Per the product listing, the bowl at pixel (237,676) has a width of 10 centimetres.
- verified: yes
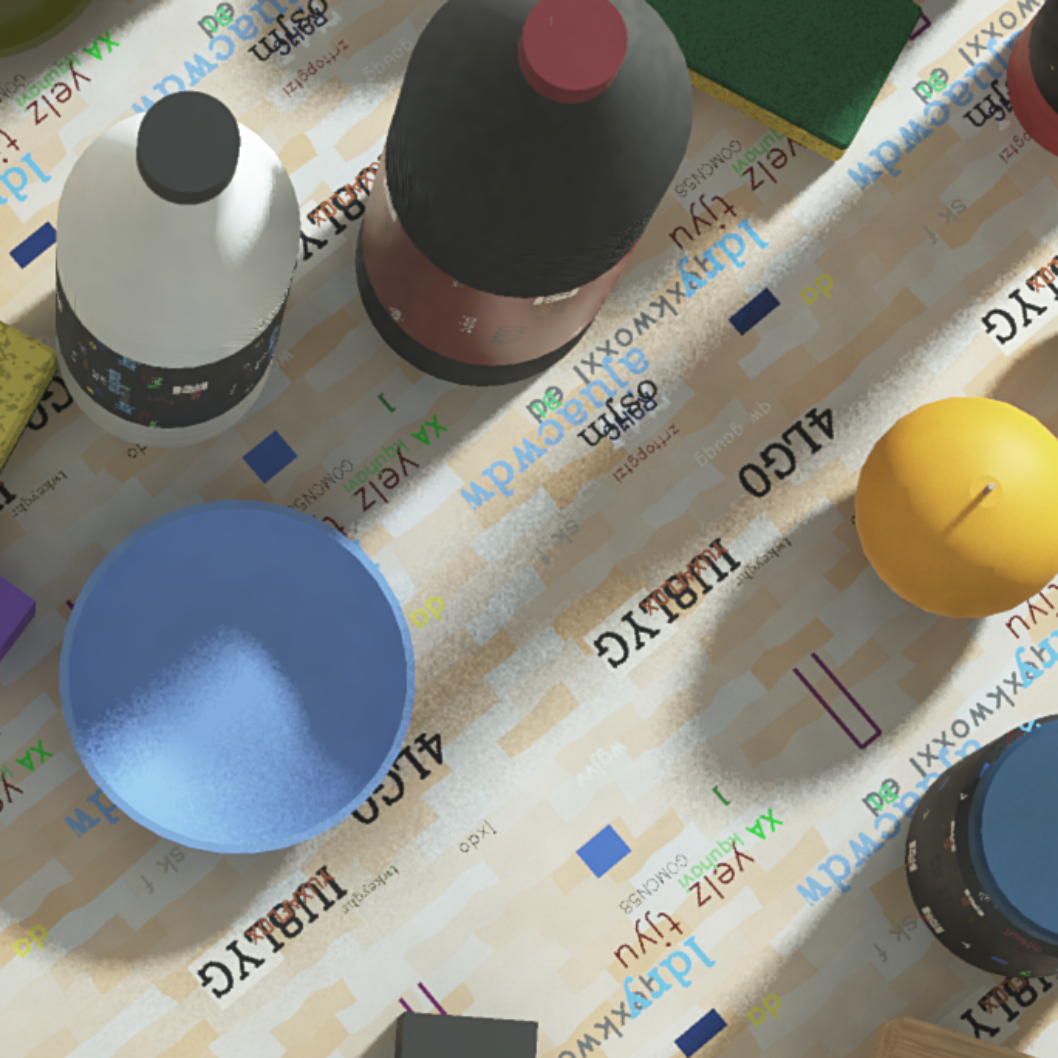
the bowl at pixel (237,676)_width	10 centimetres.
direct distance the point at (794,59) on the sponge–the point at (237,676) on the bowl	24 centimetres.
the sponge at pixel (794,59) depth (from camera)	142 centimetres.
